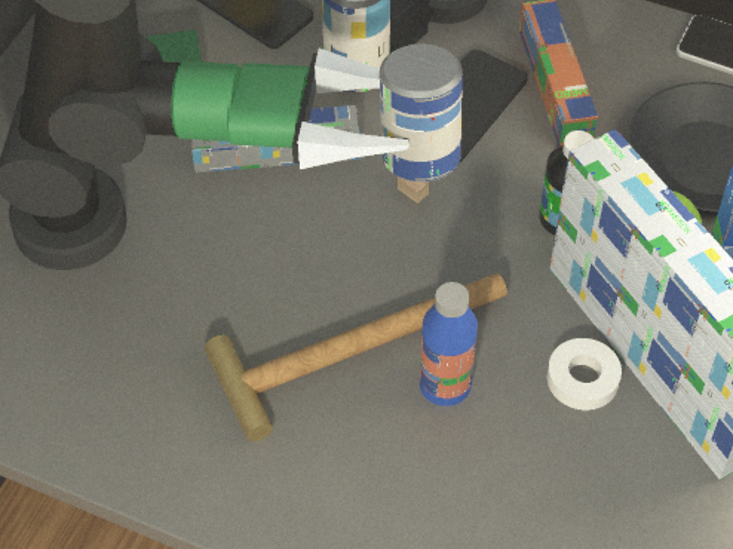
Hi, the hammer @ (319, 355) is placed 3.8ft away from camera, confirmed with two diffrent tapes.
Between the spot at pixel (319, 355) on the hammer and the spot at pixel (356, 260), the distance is 0.3ft.
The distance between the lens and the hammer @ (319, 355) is 3.8ft.
